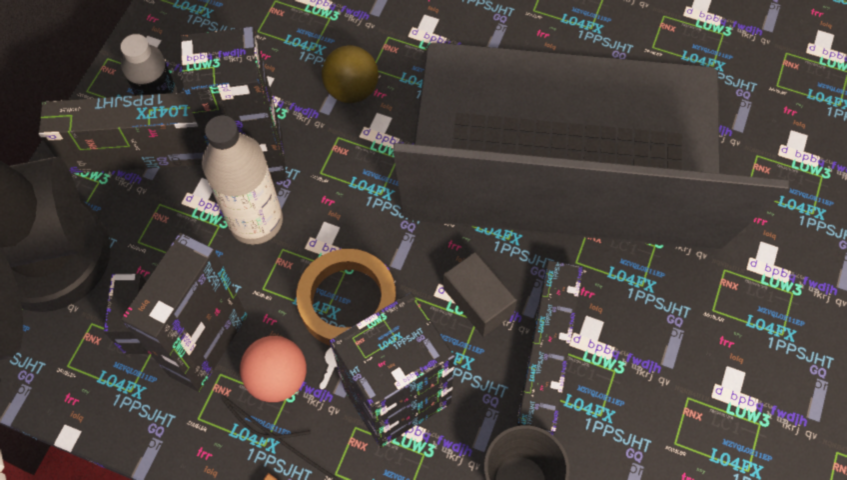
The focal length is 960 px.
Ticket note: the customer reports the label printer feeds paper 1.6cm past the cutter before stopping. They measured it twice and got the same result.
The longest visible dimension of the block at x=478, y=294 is 8cm.
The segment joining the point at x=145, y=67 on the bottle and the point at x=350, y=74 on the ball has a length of 23cm.
